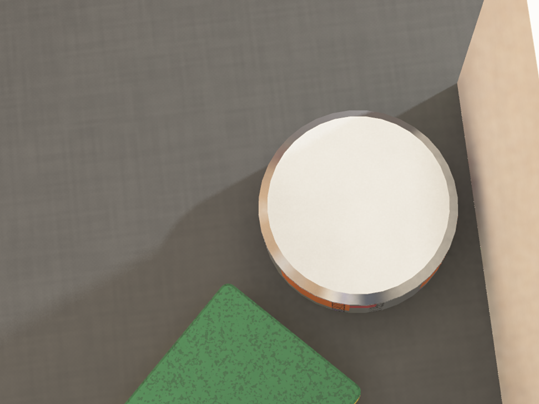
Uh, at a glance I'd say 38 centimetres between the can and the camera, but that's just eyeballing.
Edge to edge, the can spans 8 centimetres.
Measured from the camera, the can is 48 centimetres away.
